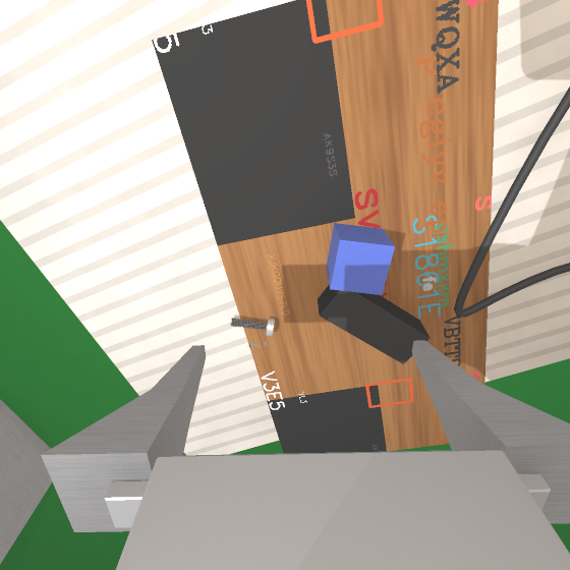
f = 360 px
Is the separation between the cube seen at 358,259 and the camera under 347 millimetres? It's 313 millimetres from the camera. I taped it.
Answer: yes
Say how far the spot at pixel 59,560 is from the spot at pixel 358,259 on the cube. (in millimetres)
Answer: 3099
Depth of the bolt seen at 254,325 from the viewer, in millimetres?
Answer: 386
